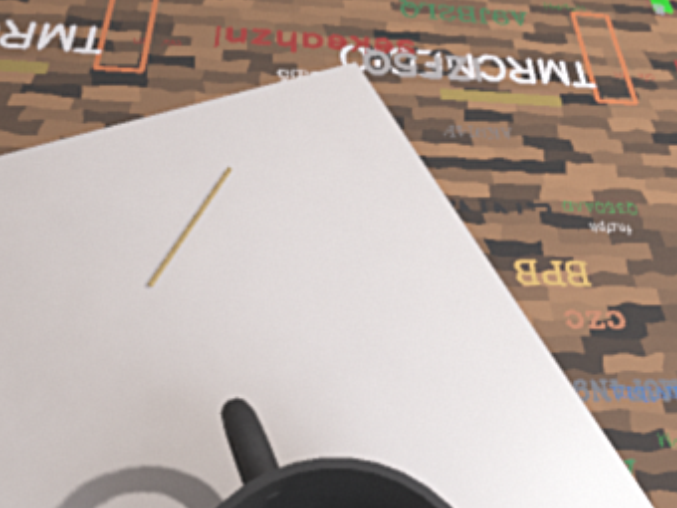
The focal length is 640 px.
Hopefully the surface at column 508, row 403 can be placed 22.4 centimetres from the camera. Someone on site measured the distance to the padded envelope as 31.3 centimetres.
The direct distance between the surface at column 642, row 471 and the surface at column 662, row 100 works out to 25.1 centimetres.
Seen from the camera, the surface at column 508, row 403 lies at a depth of 29.9 centimetres.
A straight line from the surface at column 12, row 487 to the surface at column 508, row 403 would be 21.5 centimetres long.
